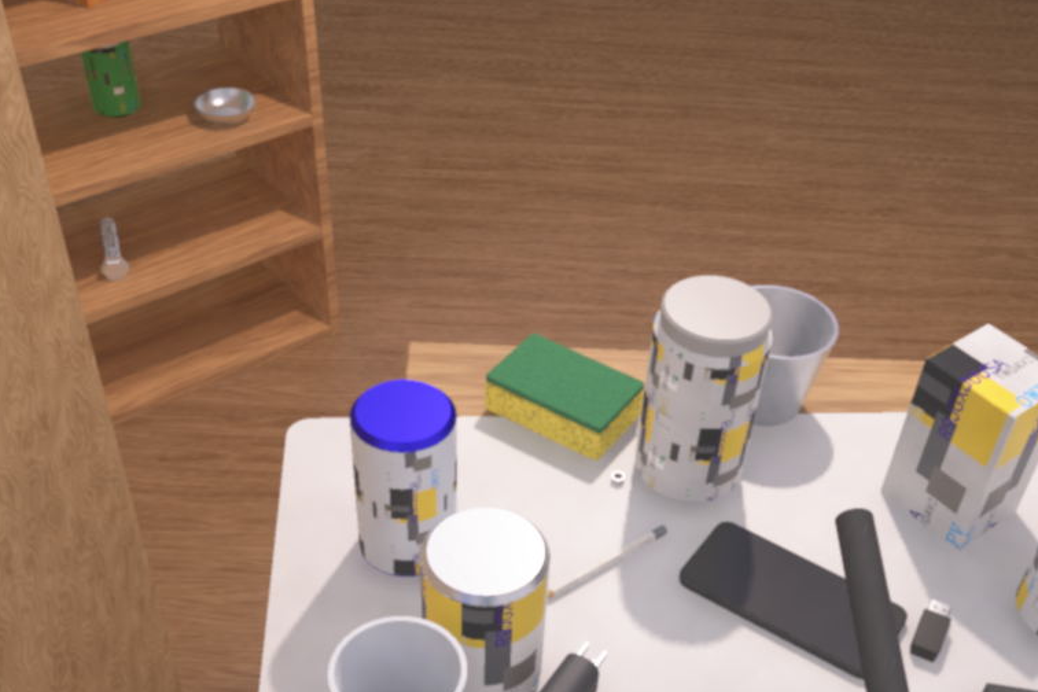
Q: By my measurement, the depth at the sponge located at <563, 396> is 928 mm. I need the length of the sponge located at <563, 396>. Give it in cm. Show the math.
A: Depth ≈ 92.8 cm (given)
Edge pixels: (497, 364), (629, 425)
Size in pixels = sqrt((629 - 497)^2 + (425 - 364)^2) = 145 px
Focal length ≈ 1240 px
Actual size = depth * size in pixels / focal length = 92.8 * 145 / 1240 = 10.9 cm
